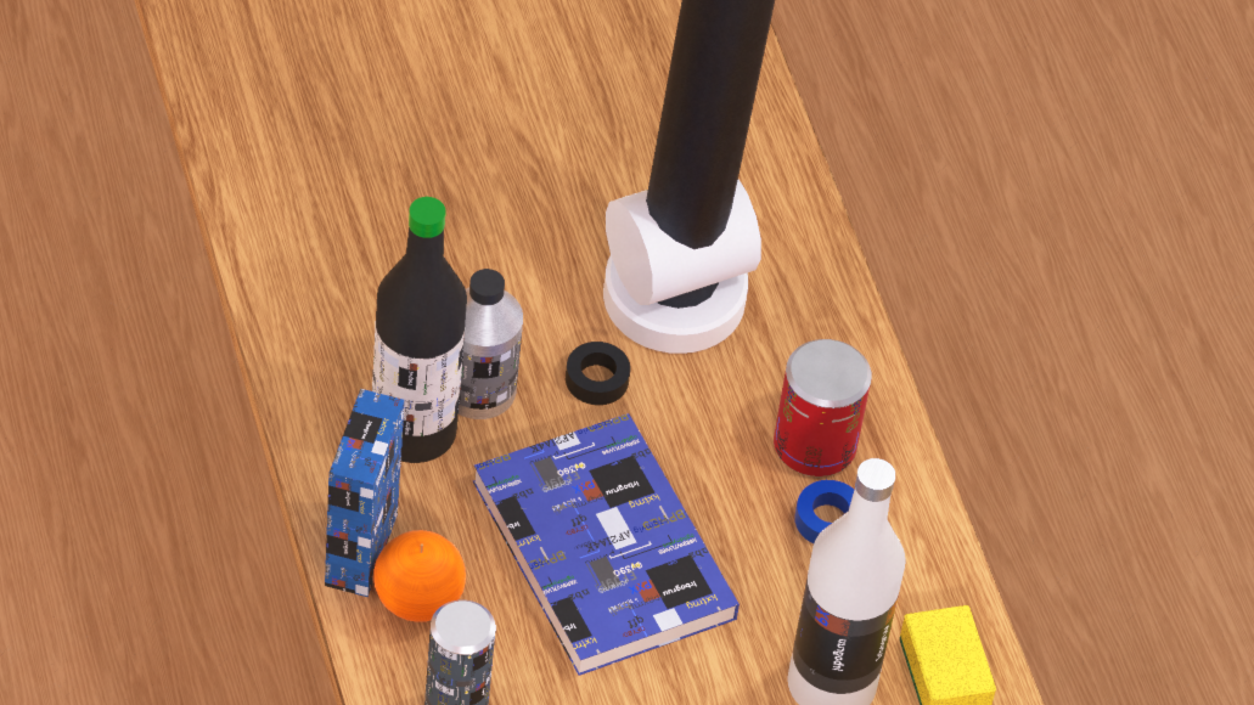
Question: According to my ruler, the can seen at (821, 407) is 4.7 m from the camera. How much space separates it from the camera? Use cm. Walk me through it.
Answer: Depth ≈ 470.0 cm (from the question)
Answer: 470.0 cm
